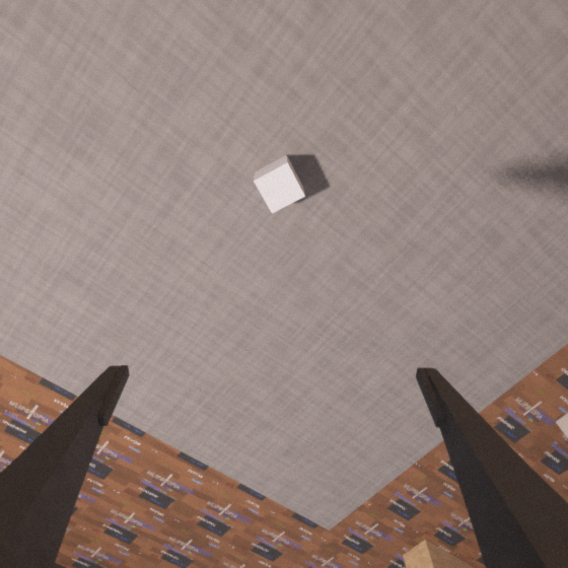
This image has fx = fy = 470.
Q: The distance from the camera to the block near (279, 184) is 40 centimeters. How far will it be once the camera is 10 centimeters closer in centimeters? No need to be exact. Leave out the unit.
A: 30
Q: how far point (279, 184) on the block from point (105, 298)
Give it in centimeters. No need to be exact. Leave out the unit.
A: 22
